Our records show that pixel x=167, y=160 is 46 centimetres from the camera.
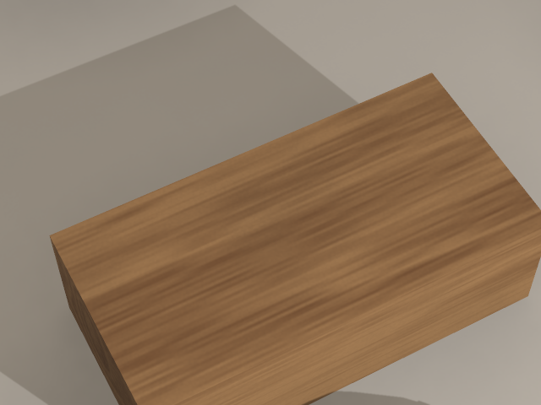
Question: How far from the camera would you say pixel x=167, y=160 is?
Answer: 46 centimetres

